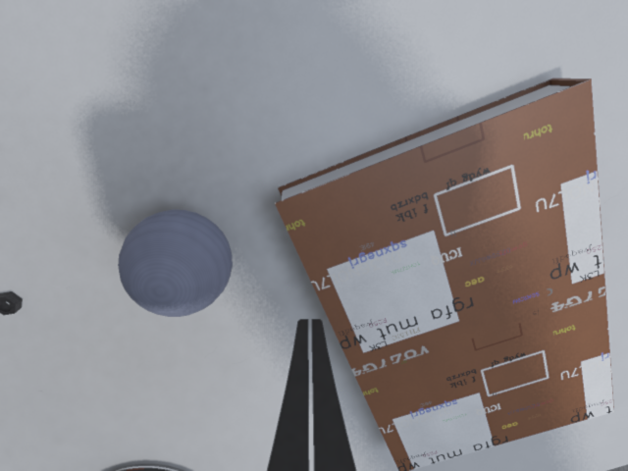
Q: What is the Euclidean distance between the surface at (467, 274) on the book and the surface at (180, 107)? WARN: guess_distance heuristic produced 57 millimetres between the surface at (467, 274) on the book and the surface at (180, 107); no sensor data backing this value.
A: 136 millimetres
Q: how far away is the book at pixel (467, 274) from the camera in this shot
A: The book at pixel (467, 274) sits about 155 millimetres away.
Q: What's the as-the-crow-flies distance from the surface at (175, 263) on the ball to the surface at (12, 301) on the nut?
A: About 105 millimetres apart.
